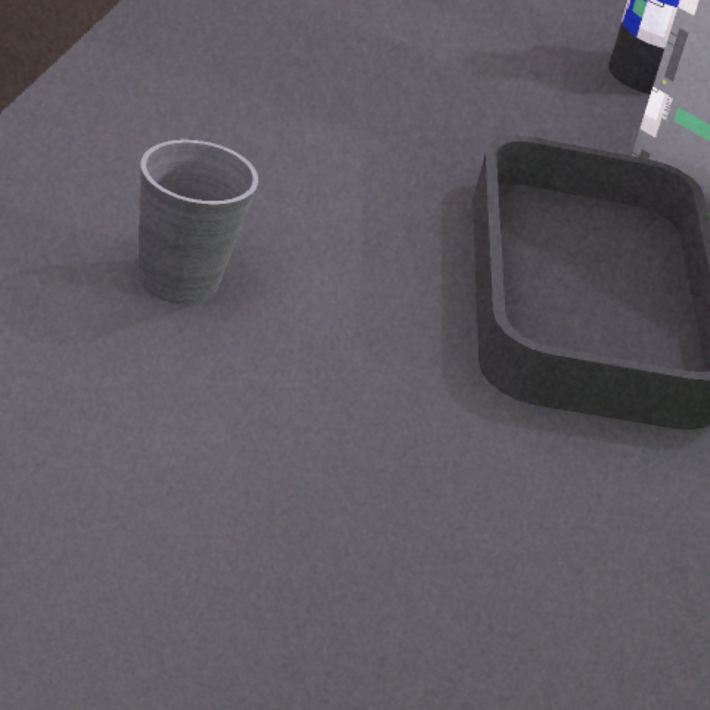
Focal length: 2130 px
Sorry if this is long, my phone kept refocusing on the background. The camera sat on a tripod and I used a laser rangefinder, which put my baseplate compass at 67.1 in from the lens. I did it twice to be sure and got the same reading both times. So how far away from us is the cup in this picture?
The depth is 46.4 in.

